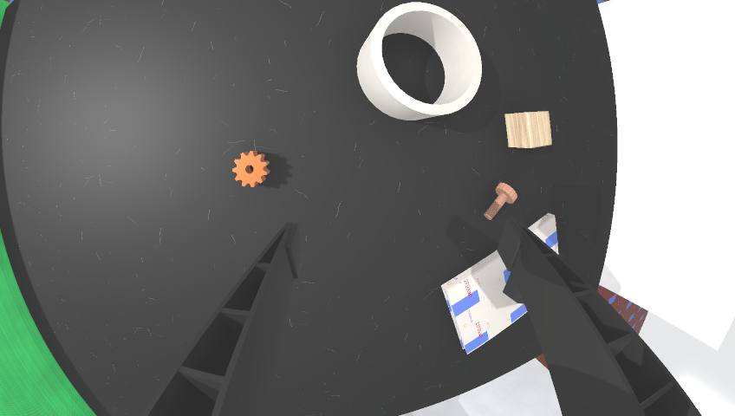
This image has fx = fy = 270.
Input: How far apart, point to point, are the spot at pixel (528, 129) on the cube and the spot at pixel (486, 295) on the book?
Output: I'd say 0.185 m.
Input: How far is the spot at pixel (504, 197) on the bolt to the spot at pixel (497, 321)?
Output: The distance is about 0.163 m.
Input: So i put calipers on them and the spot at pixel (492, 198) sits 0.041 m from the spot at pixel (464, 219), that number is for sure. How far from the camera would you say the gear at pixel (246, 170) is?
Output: 0.192 m.
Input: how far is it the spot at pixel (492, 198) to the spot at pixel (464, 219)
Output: I get 0.041 m.
